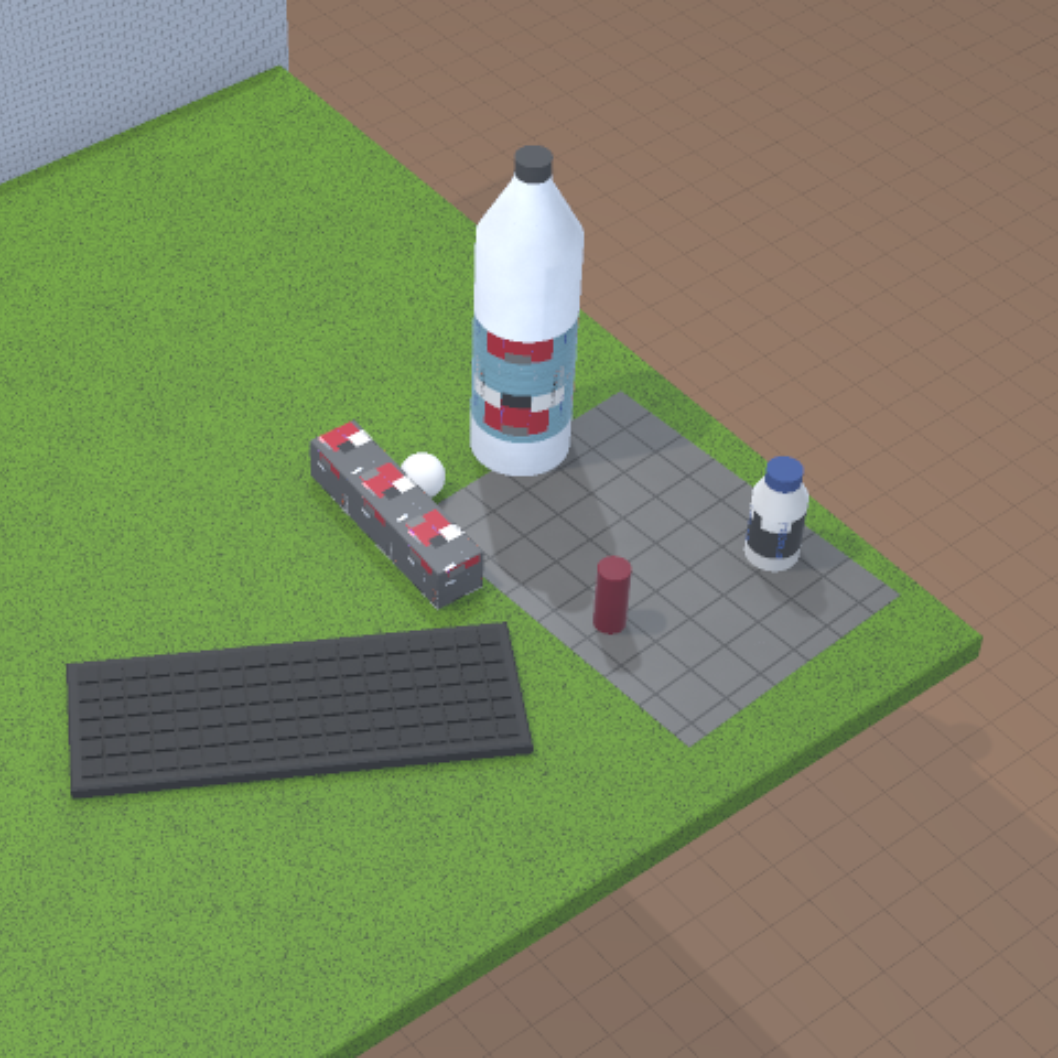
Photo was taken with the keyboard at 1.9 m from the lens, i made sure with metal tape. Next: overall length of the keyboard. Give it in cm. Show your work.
Depth = 190.0 cm, as given
Opposite edges: (69, 731), (519, 687)
Span in pixels = √((519 − 69)² + (731 − 687)²) = 452 px
Focal length ≈ 2350 px
Real span = depth × span in pixels / focal length = 190.0 × 452 / 2350 = 36.5 cm
